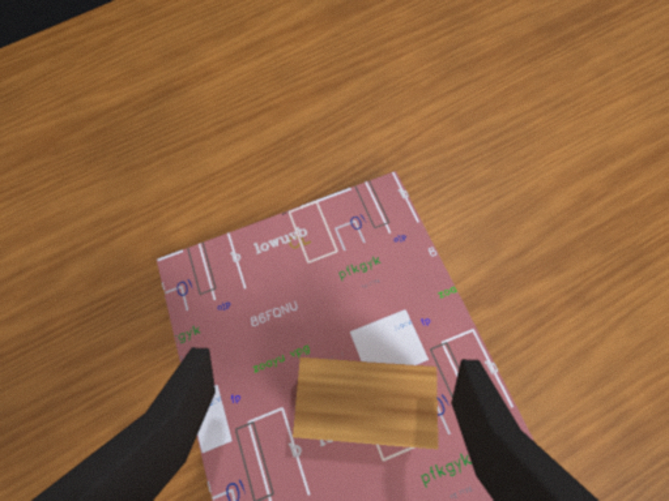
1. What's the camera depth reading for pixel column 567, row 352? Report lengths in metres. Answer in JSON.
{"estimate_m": 0.2}
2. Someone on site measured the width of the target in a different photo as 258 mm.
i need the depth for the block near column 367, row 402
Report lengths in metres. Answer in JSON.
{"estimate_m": 0.145}
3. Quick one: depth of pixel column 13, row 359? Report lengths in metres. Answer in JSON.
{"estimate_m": 0.215}
